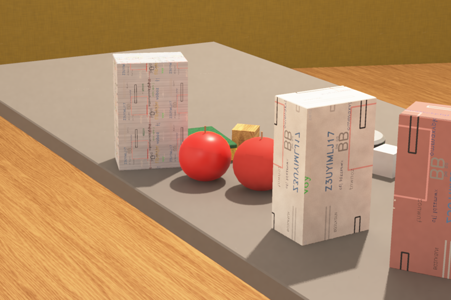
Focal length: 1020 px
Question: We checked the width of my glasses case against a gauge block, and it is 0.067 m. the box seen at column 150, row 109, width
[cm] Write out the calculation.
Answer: Distance from the camera ≈ 142.7 cm
Edges: (114, 112), (187, 110)
Span in pixels = √((187 − 114)² + (112 − 110)²) = 73 px
True span = distance from the camera × span in pixels ÷ focal length = 142.7 × 73 ÷ 1020 = 10.2 cm
